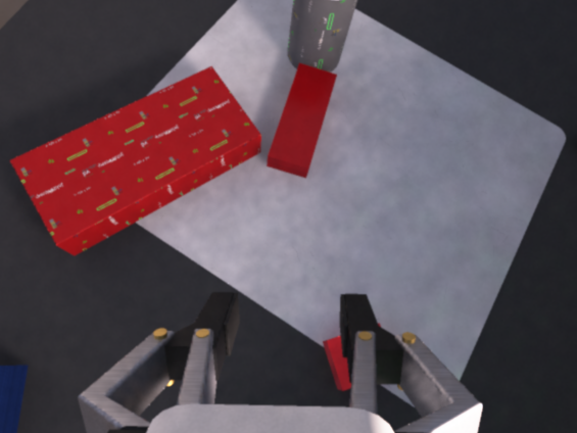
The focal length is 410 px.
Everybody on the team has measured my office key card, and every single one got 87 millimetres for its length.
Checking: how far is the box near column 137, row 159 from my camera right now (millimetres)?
approximately 406 millimetres

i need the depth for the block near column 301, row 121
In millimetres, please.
approximately 455 millimetres

